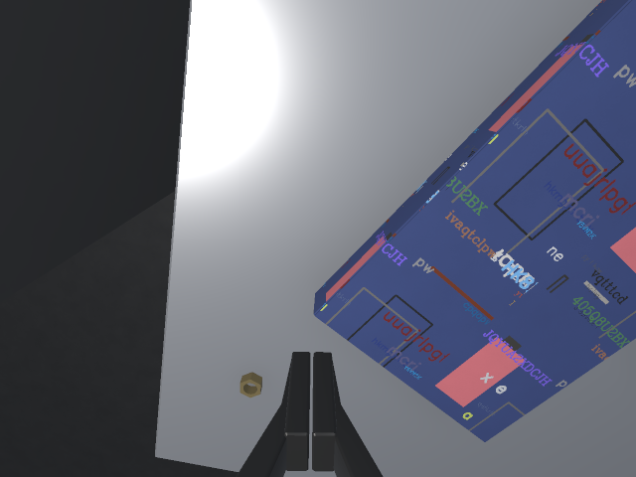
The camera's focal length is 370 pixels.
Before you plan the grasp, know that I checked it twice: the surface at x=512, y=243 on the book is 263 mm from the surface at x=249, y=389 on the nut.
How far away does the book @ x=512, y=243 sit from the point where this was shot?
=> 264 mm
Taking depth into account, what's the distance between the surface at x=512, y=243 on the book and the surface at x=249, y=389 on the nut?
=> 263 mm
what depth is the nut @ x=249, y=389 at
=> 358 mm
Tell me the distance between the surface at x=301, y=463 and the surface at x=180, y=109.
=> 1189 mm
